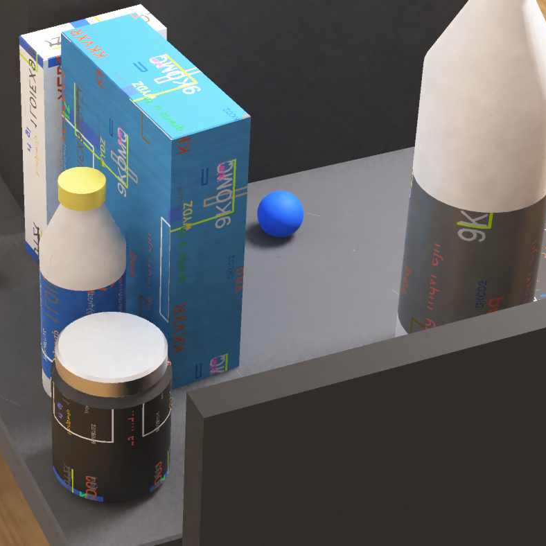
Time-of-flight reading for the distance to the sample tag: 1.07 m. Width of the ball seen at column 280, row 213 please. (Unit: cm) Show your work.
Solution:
Distance ≈ 150.4 cm
Edges: (257, 213), (303, 213)
Apparent size = 303 − 257 = 46 px
Focal length ≈ 2070 px
Physical size = distance × apparent size ÷ focal length = 150.4 × 46 ÷ 2070 = 3.3 cm
